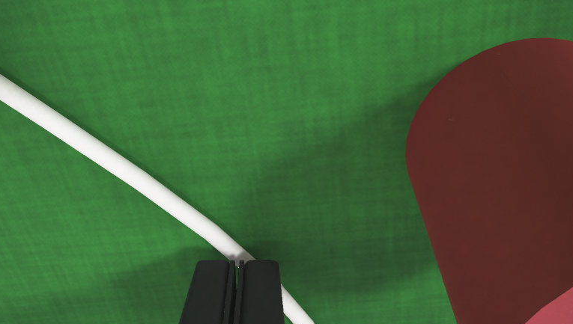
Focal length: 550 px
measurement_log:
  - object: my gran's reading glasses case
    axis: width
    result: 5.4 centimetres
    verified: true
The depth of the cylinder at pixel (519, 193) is 7.6 centimetres.
